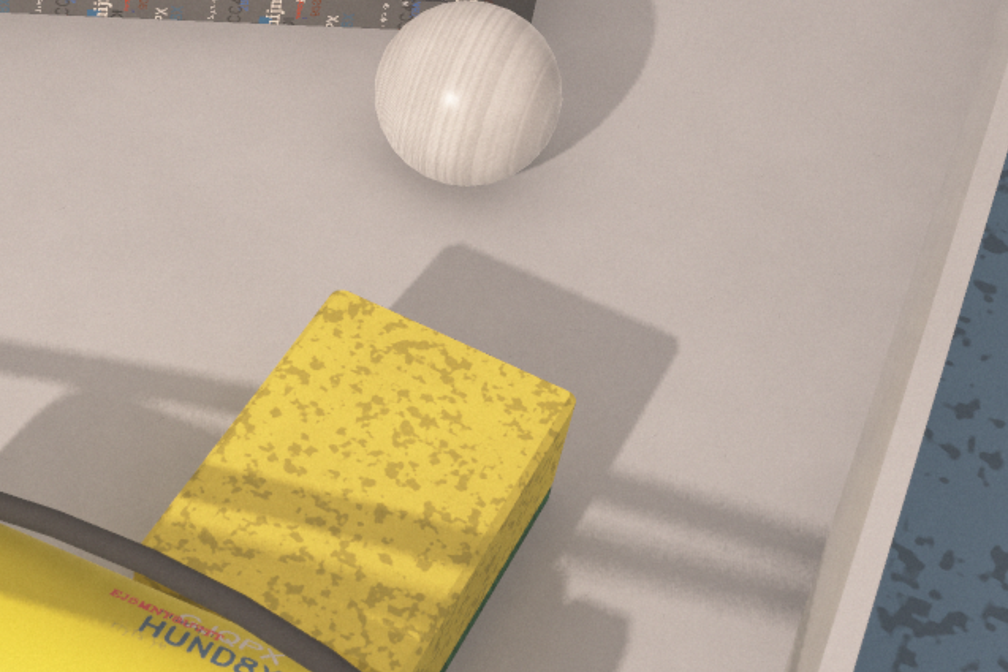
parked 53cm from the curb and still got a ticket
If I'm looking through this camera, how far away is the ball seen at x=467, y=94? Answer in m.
approximately 0.678m
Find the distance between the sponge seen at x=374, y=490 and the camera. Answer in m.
approximately 0.569m
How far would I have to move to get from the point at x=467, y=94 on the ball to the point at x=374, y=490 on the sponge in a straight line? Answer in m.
approximately 0.15m
